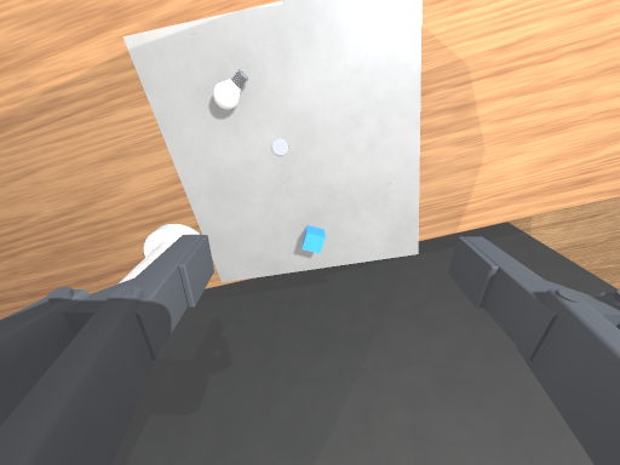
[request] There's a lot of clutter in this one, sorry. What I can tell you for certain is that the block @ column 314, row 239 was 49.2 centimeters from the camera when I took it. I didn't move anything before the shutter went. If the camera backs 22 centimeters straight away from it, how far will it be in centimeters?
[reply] 71.2 centimeters
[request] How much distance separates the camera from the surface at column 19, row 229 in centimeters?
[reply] Roughly 52.4 centimeters
